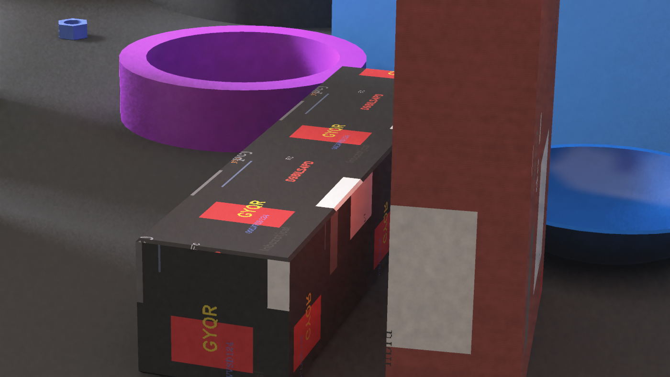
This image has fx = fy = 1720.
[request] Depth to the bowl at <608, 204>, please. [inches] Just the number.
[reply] 22.8
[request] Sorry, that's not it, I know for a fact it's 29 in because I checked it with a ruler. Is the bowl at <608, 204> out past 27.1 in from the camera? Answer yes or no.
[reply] yes
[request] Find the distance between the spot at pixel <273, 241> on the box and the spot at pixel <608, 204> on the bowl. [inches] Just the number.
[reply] 8.6
